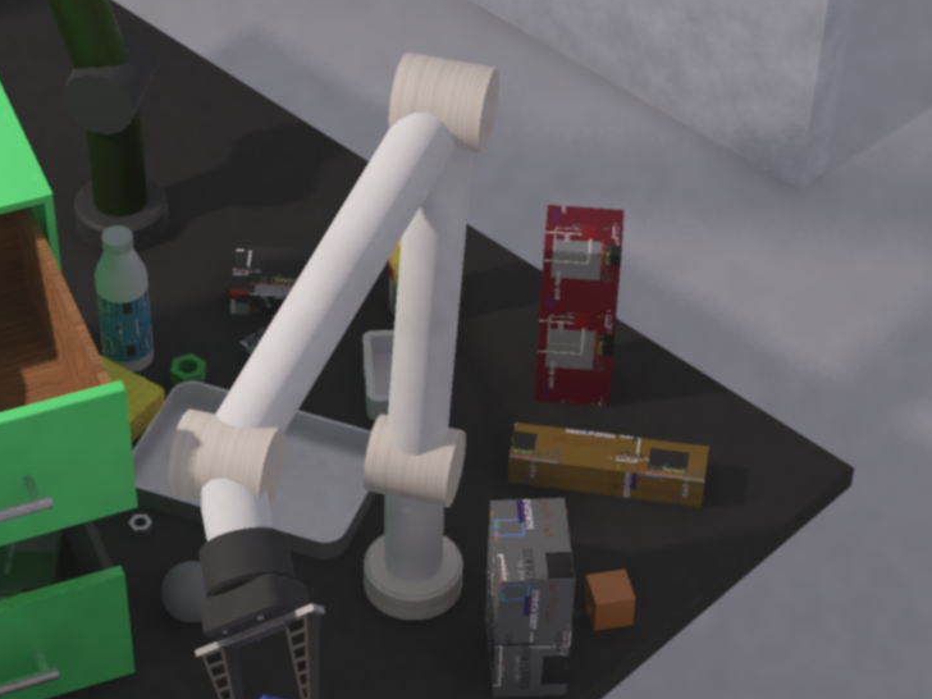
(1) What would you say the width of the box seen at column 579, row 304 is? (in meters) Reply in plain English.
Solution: About 0.07 meters.
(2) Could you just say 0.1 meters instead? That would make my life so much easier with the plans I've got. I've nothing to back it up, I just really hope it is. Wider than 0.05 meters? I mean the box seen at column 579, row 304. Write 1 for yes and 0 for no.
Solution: 1
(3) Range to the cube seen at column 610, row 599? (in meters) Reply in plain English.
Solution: Depth: 2.45 meters.
